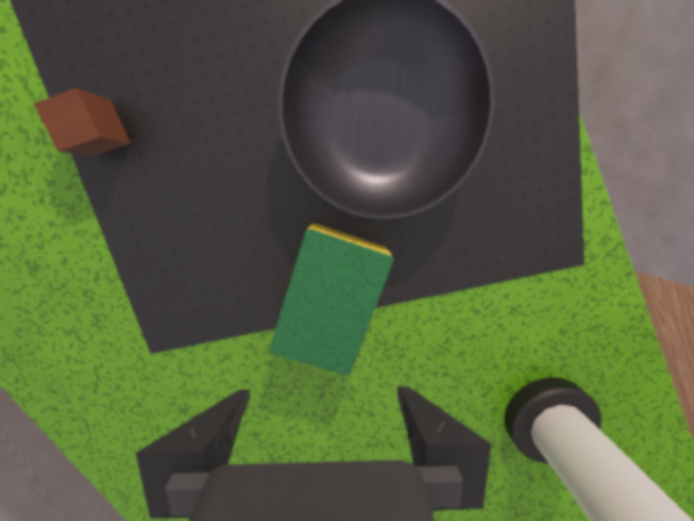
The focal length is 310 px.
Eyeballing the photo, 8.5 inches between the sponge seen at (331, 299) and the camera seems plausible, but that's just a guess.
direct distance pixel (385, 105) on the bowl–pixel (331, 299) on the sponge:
6.5 inches
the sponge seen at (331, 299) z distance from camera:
10.1 inches
